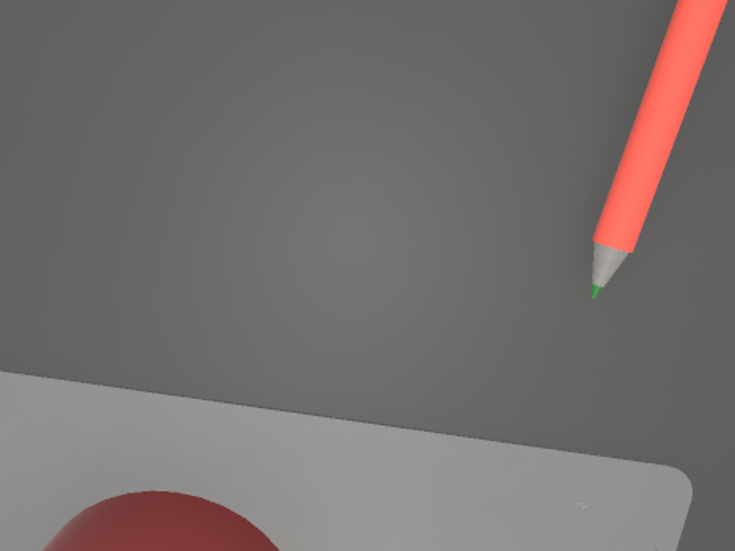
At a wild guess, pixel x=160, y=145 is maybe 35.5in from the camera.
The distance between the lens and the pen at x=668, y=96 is 5.7in.
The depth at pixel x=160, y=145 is 6.6in.
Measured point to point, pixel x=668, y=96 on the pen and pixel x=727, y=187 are 1.3in apart.
